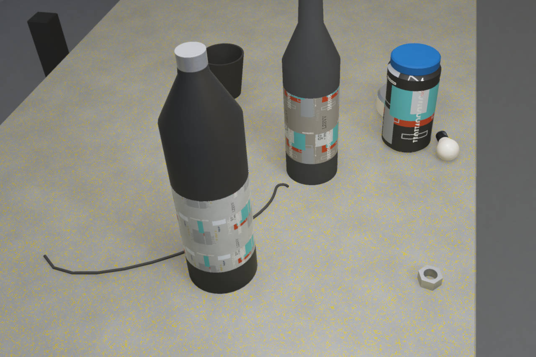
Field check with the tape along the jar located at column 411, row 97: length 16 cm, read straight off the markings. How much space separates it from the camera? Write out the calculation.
Real size ~ 16.0 cm (given)
Opposite edges: (406, 152), (416, 43)
Apparent size = sqrt((416 - 406)**2 + (152 - 43)**2) = 109 px
Focal length ~ 620 px
Depth = focal length * real size / apparent size = 620 * 16.0 / 109 = 91.0 cm
